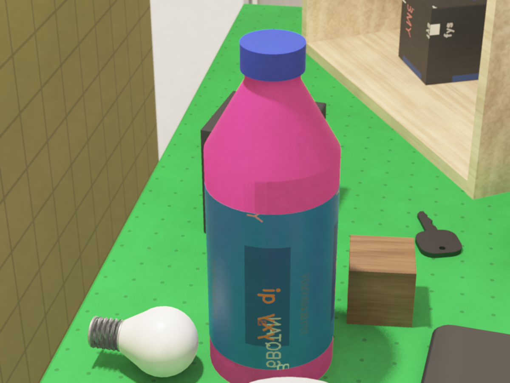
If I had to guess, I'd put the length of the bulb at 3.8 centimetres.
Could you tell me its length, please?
4.8 centimetres.
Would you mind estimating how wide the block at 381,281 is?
3.6 centimetres.
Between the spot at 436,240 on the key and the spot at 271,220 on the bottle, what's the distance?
19.9 centimetres.
